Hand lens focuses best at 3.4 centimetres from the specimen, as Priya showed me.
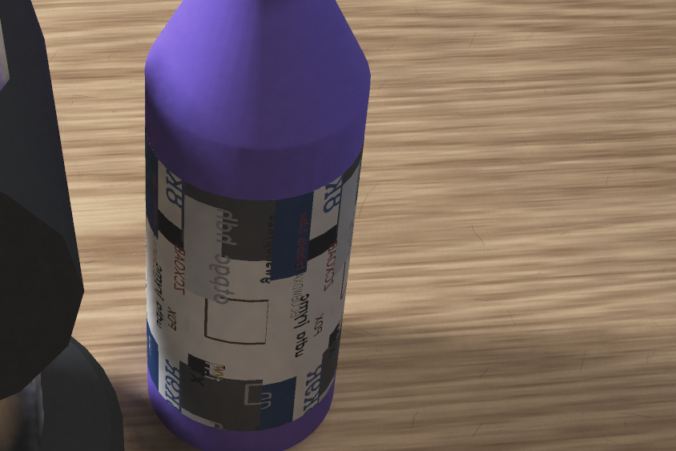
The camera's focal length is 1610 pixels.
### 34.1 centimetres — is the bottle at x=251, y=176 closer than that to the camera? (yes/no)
No

